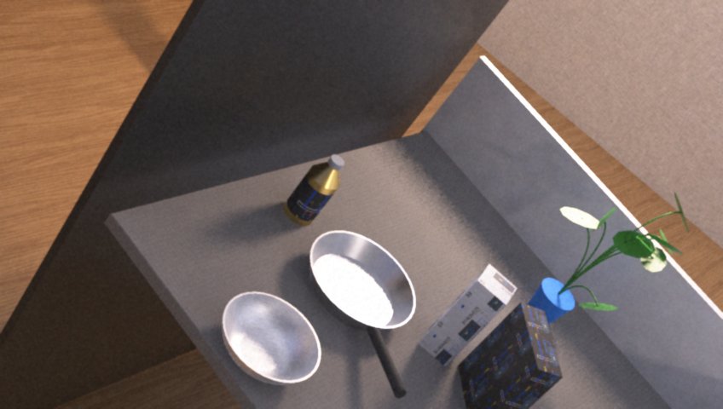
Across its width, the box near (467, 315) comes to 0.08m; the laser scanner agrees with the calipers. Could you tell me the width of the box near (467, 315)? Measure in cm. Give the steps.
Real span = 8.0 cm (as stated)
So the width is 8.0 cm.
